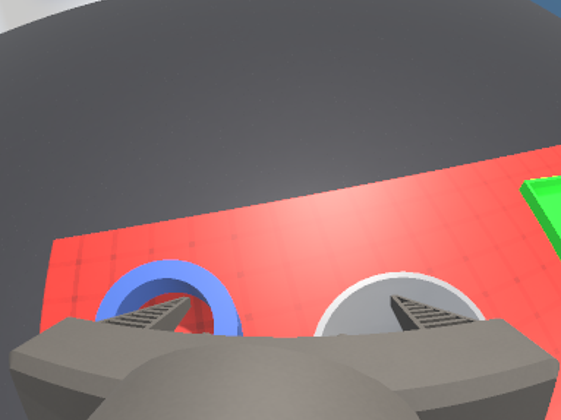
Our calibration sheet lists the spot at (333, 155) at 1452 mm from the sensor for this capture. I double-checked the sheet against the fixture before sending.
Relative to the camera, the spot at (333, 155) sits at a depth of 1452 mm.
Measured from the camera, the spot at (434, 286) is 149 mm away.
